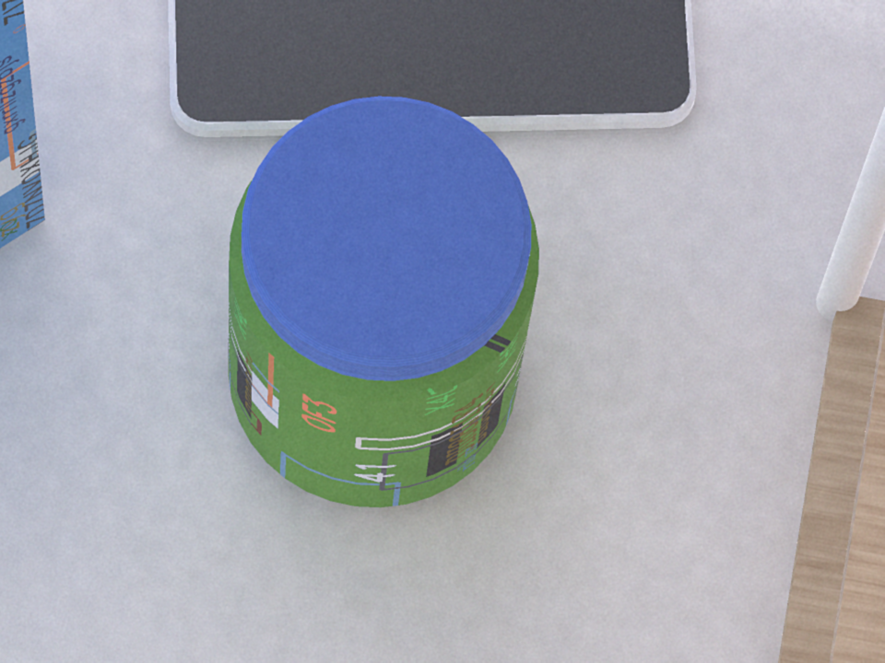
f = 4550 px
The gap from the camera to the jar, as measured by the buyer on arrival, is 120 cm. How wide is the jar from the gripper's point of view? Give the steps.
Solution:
Depth ~ 120.0 cm (from the question)
Endpoints: (229, 302), (533, 302)
Size in pixels = 533 - 229 = 304 px
Physical size = depth * size in pixels / focal length = 120.0 * 304 / 4550 = 8.0 cm
